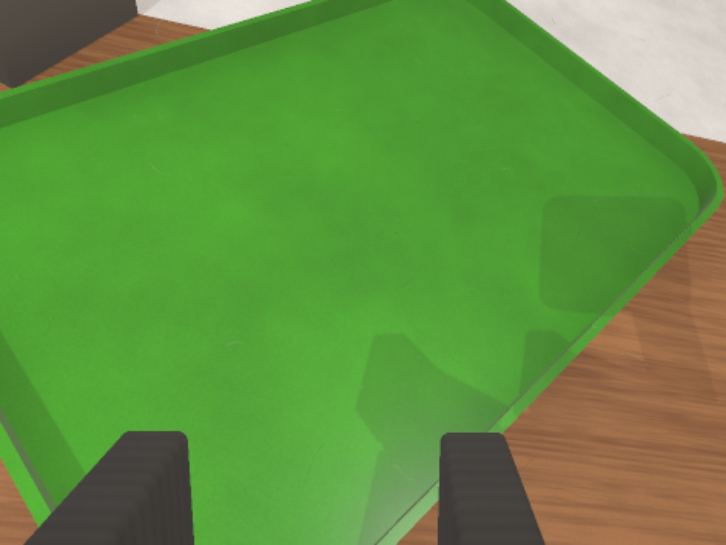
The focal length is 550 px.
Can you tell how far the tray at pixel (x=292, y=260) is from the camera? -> about 198 millimeters
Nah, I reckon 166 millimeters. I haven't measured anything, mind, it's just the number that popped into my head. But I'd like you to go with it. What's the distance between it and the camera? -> about 198 millimeters
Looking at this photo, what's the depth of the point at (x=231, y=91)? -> about 237 millimeters
